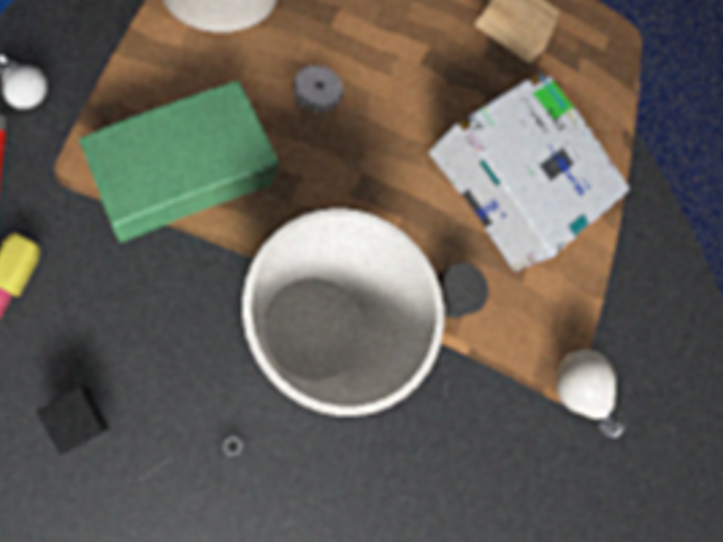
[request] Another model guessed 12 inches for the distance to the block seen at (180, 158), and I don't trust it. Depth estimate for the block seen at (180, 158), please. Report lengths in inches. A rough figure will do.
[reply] 11 inches
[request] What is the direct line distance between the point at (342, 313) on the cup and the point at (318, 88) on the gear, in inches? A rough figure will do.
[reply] 6 inches
